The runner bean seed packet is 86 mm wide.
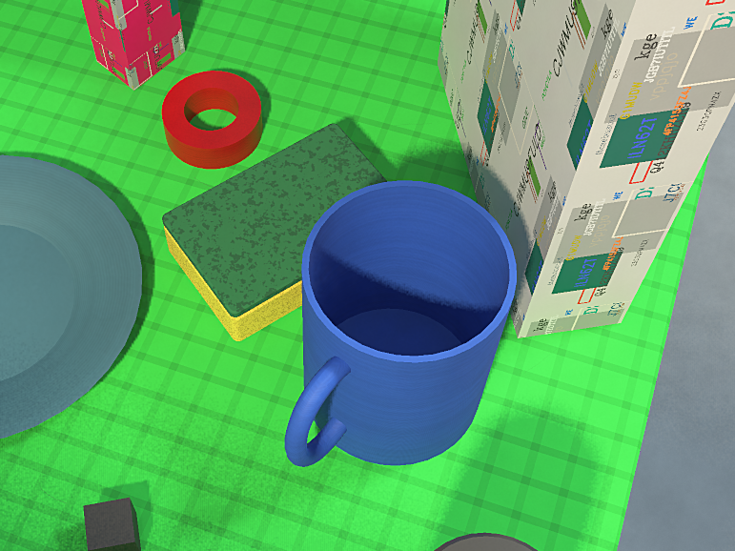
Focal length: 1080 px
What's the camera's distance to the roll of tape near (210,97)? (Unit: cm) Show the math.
Real size ≈ 5.7 cm
Endpoints: (164, 126), (261, 113)
Size in pixels = √((261 - 164)² + (126 - 113)²) = 98 px
Depth = focal length × real size / size in pixels = 1080 × 5.7 / 98 = 62.8 cm
